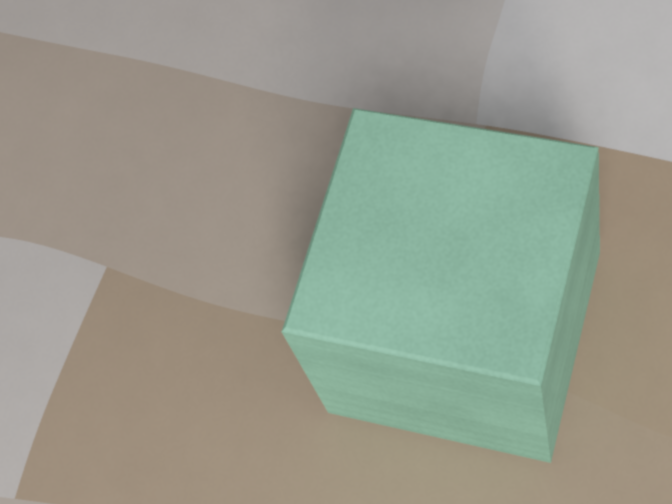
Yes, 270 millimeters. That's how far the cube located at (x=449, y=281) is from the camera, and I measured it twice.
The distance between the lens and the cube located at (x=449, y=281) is 270 millimeters.
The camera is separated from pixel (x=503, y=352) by 262 millimeters.
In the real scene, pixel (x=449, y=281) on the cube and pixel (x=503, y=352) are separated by 19 millimeters, point to point.
